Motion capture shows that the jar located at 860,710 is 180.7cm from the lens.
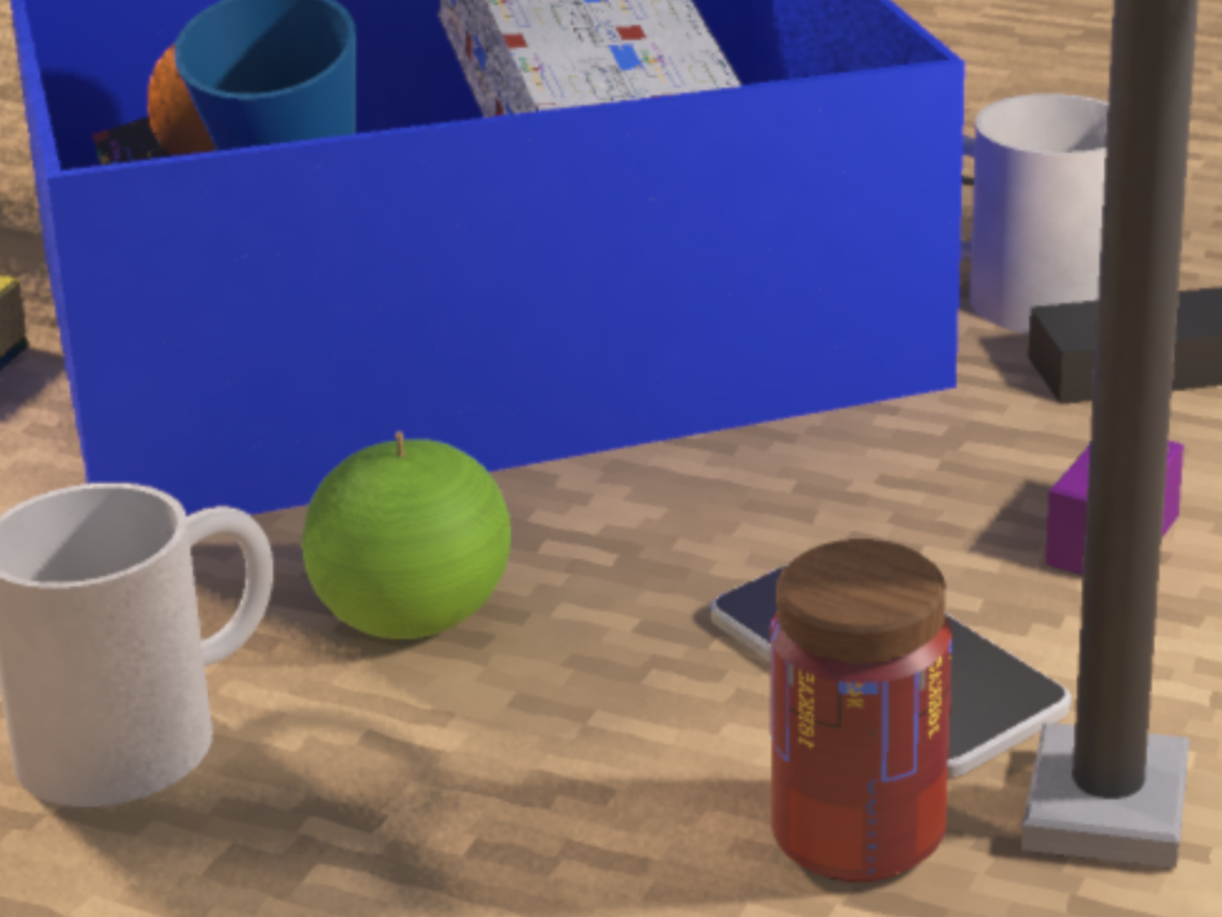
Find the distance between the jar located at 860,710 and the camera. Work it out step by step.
Depth ≈ 180.7 cm (given)
So the depth is 180.7 cm.
